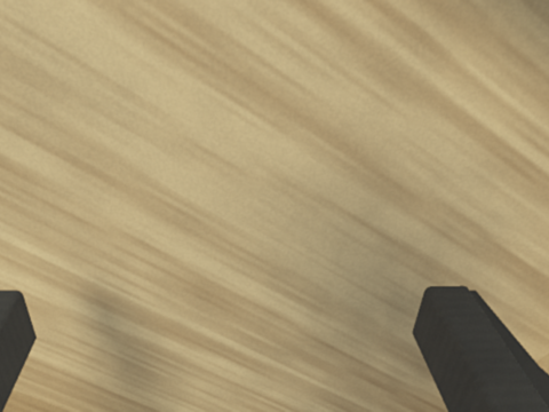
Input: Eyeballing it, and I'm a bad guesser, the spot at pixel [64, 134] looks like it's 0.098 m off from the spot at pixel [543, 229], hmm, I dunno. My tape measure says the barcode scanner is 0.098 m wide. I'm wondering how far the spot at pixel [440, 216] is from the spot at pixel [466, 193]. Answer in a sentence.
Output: From the spot at pixel [466, 193] to the spot at pixel [440, 216] it is 0.008 m.
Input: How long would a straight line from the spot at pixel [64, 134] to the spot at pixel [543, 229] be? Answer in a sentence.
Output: A straight line from the spot at pixel [64, 134] to the spot at pixel [543, 229] would be 0.119 m long.
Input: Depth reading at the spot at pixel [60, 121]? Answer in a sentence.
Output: Measured from the camera, the spot at pixel [60, 121] is 0.1 m away.
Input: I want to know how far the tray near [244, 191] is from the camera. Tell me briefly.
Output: The depth of the tray near [244, 191] is 0.111 m.
